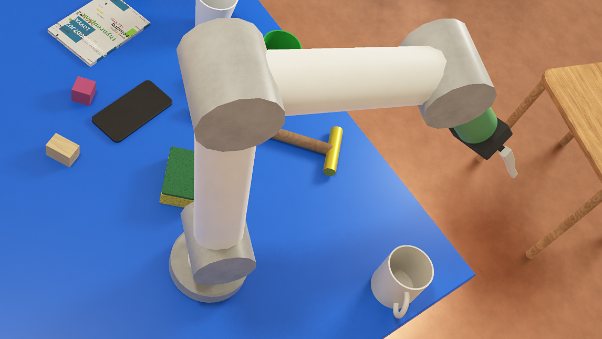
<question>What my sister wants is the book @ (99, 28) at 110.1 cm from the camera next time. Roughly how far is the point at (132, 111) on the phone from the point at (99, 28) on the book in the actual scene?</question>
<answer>roughly 21.9 cm</answer>
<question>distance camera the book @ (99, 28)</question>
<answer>roughly 153.7 cm</answer>
